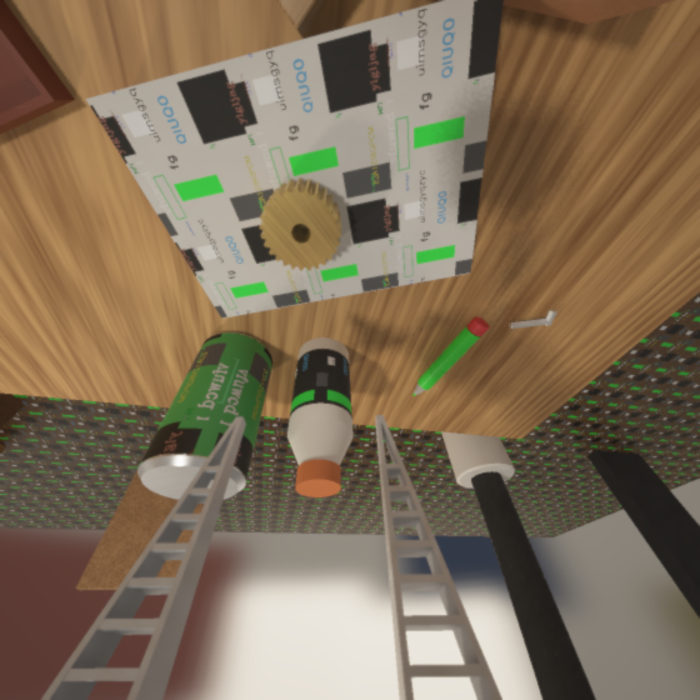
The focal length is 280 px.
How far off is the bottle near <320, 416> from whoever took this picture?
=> The bottle near <320, 416> sits about 7.7 inches away.
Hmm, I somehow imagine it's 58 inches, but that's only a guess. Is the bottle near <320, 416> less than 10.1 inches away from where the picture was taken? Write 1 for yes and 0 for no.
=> 1
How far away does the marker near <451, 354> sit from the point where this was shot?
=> It's 10.3 inches away.
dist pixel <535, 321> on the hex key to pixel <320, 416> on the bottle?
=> About 8.2 inches.
